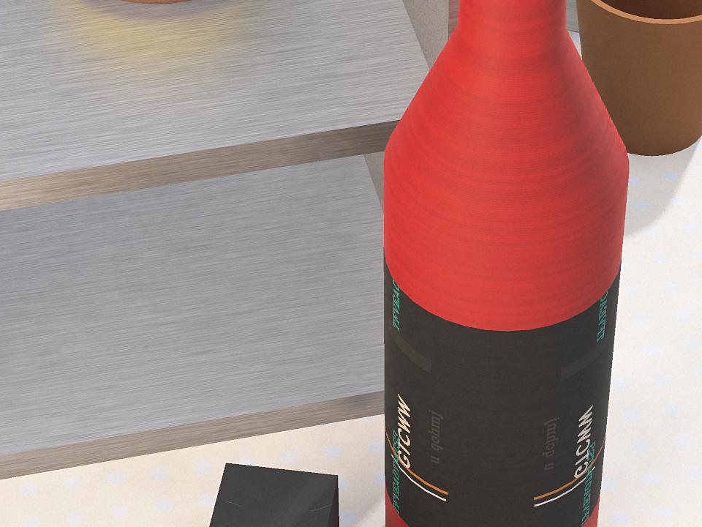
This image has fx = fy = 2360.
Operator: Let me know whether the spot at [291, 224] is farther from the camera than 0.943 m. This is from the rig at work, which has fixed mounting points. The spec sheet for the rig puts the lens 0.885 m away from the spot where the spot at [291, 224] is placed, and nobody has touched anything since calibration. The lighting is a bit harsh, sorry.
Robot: No.
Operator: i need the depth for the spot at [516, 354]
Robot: About 0.673 m.
